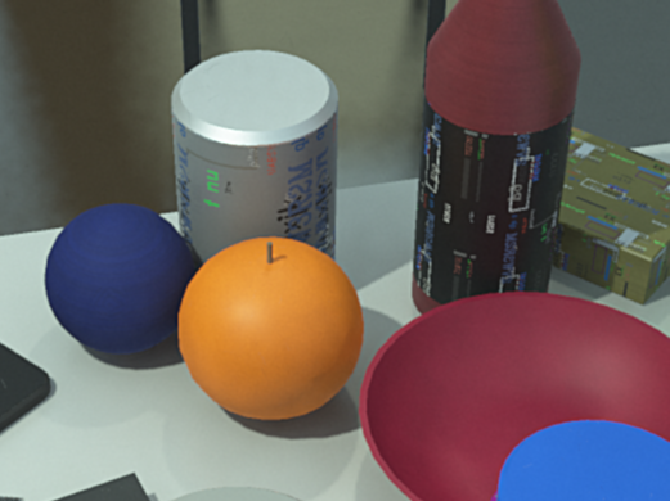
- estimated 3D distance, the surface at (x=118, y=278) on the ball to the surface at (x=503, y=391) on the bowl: 17.7 centimetres
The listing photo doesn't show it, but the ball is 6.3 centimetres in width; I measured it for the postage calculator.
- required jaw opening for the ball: 6.3 centimetres
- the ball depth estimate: 65.4 centimetres
